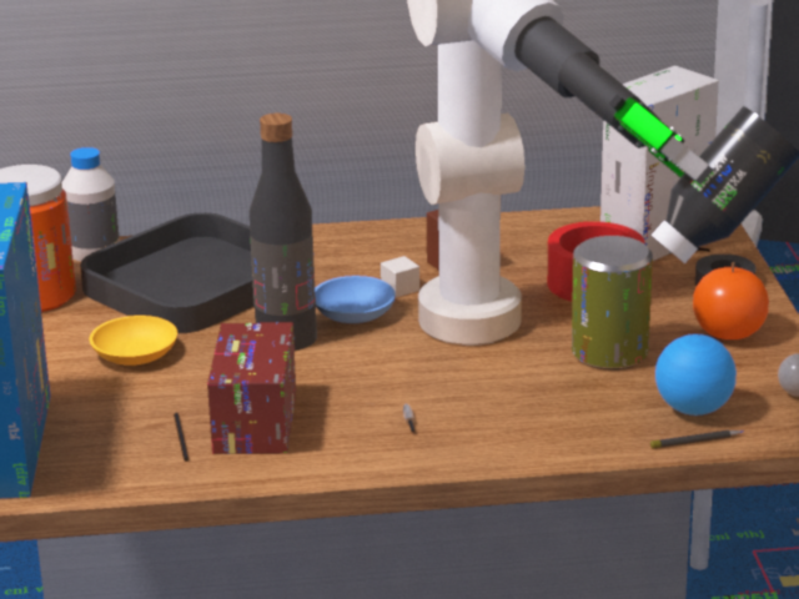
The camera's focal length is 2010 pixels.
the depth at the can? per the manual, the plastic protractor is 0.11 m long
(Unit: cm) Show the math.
True size ≈ 12.7 cm
Opposite edges: (610, 370), (613, 236)
Size in pixels = √((613 − 610)² + (370 − 236)²) = 134 px
Distance from the camera = focal length × true size / size in pixels = 2010 × 12.7 / 134 = 190.5 cm
